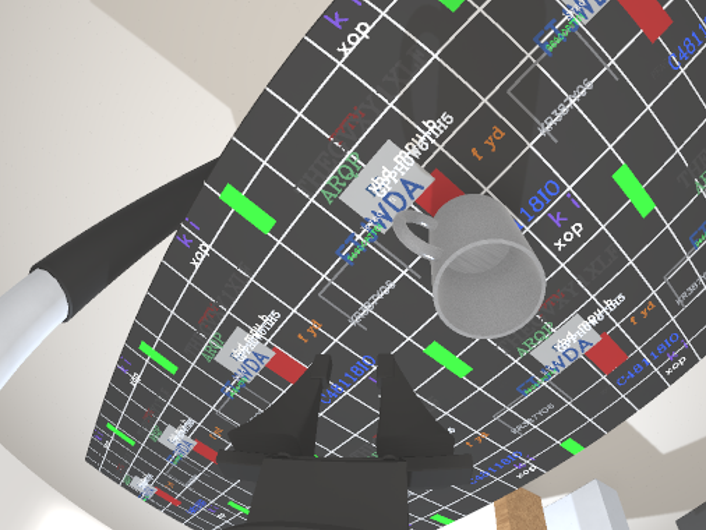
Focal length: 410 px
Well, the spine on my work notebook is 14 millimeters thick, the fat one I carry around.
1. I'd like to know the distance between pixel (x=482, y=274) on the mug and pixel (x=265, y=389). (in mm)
~290 millimeters
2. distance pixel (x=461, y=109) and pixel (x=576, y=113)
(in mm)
~100 millimeters
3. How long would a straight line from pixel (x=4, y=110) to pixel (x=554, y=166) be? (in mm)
~2016 millimeters
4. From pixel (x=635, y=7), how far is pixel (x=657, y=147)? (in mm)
~128 millimeters
